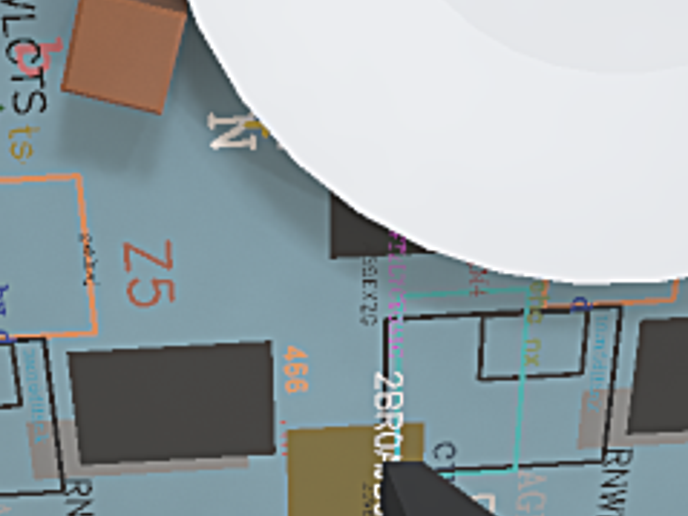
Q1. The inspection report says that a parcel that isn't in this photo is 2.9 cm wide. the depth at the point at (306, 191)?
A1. Approx. 32.6 cm.

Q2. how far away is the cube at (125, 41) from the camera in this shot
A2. Approx. 28 cm.

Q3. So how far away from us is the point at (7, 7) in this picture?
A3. Approx. 29.7 cm.

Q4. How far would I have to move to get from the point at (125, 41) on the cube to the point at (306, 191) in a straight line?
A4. Approx. 6.9 cm.

